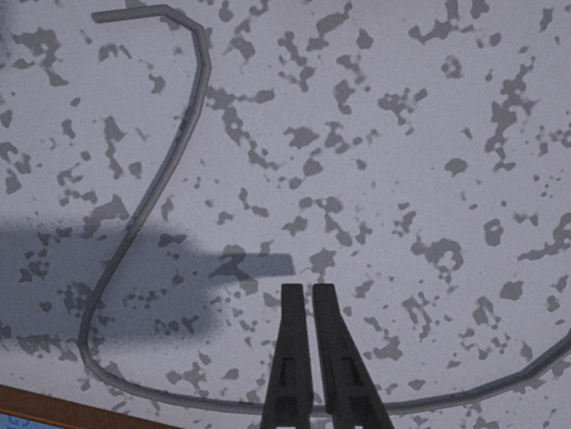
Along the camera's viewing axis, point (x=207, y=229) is 123 mm out.
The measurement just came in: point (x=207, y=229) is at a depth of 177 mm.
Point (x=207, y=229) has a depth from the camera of 177 mm.
